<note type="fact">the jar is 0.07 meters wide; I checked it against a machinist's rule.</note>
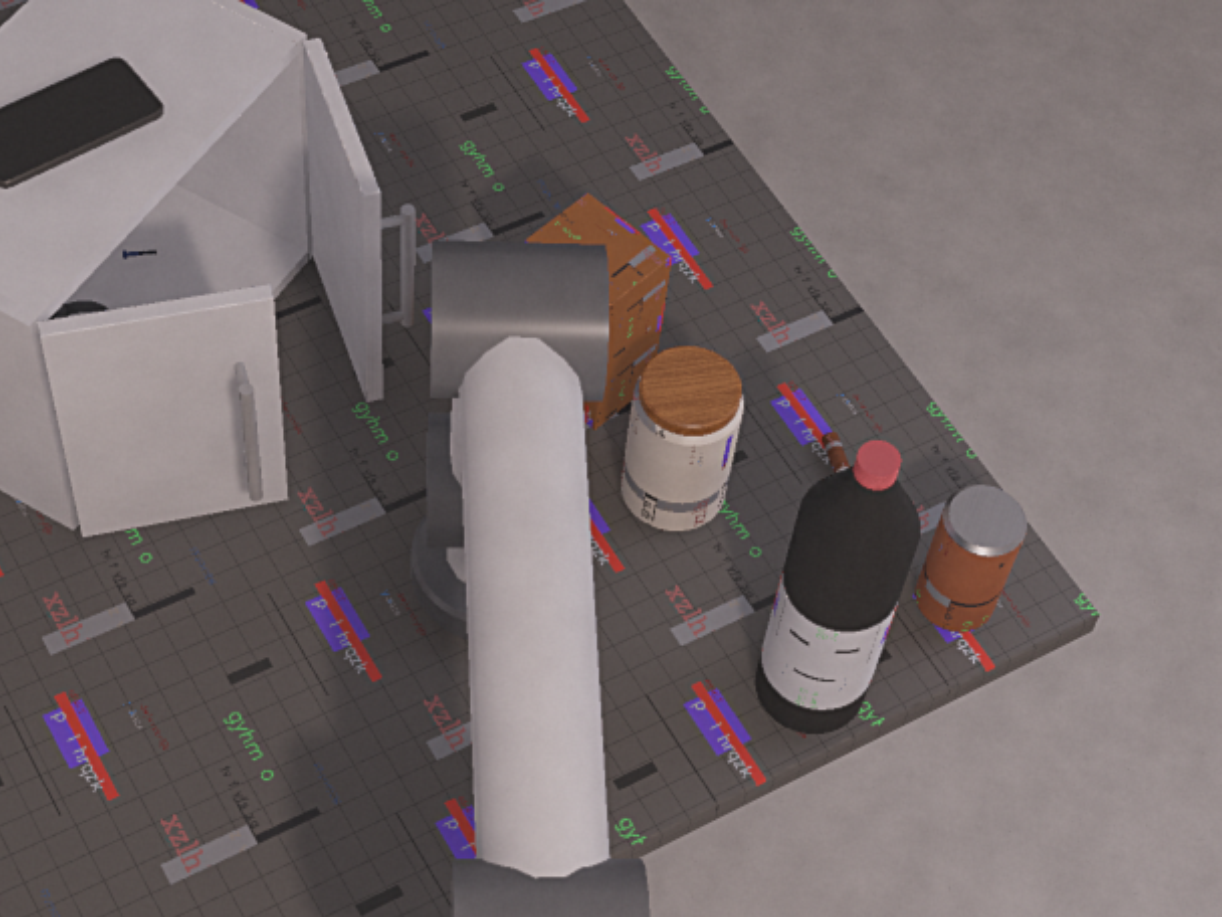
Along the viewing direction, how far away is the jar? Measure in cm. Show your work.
True size = 7.0 cm (from the question)
Opposite edges: (630, 431), (733, 445)
Apparent size = sqrt((733 - 630)^2 + (445 - 431)^2) = 104 px
Focal length: about 2300 px
Depth = focal length * true size / apparent size = 2300 * 7.0 / 104 = 154.8 cm
